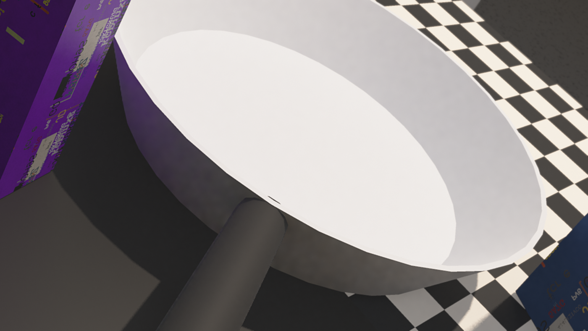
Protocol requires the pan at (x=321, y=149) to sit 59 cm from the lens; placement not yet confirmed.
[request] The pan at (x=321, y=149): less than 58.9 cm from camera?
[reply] Yep
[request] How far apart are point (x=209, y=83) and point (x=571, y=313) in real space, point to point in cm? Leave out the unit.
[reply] 21.2
